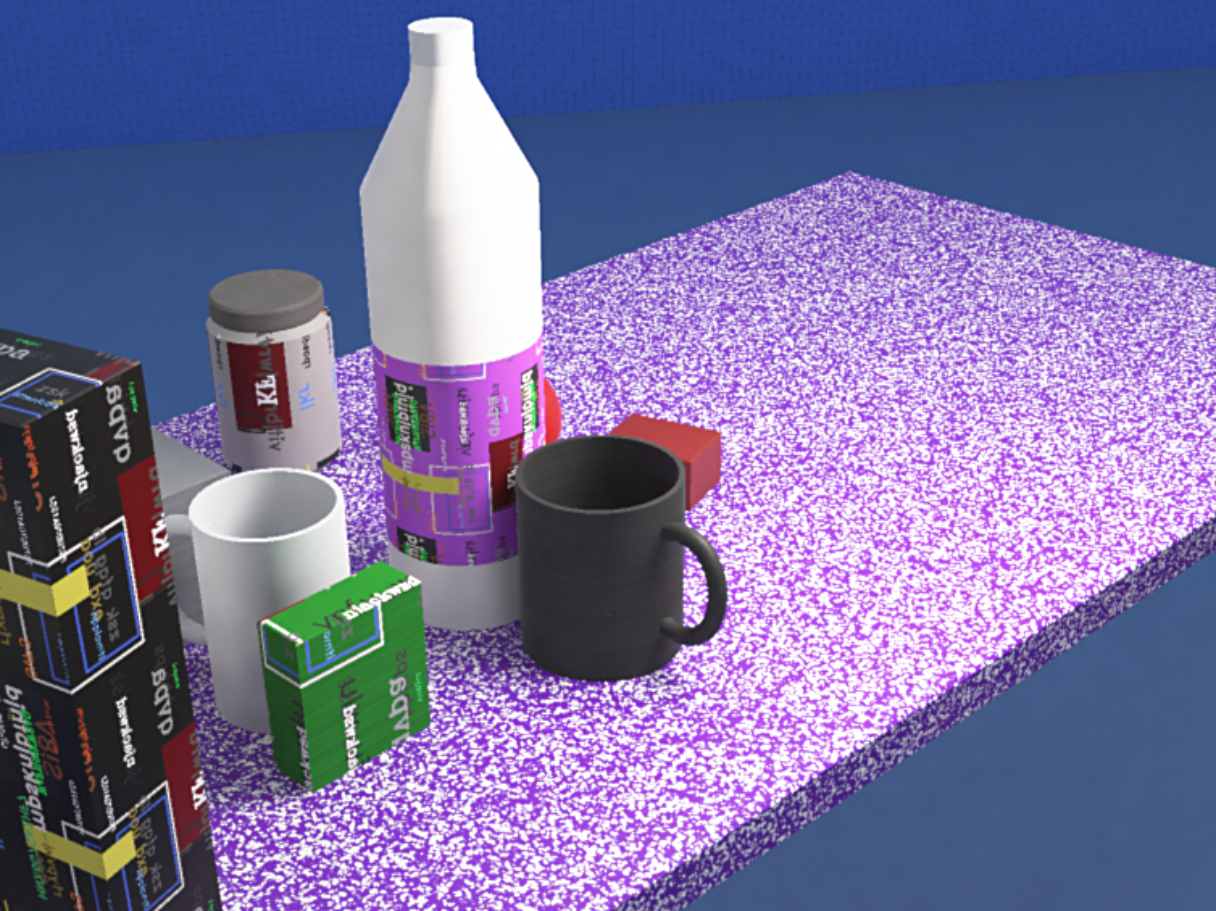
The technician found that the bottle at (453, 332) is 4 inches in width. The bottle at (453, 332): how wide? 4 inches.
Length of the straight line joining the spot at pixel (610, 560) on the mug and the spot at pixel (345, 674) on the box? Roughly 6.8 inches.
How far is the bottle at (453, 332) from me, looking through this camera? Roughly 40.3 inches.
